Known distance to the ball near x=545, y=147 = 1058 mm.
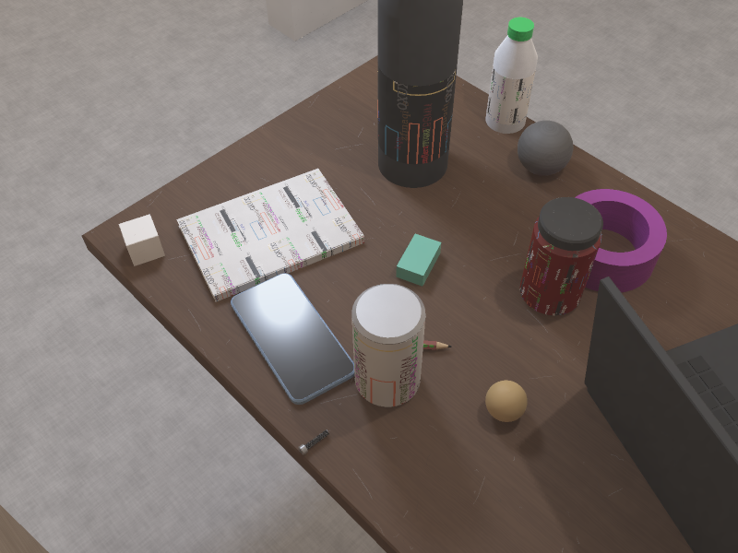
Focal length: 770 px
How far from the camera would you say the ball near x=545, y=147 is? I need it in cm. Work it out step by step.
Distance from the camera = 105.8 cm (your figure)
So the depth is 105.8 cm.
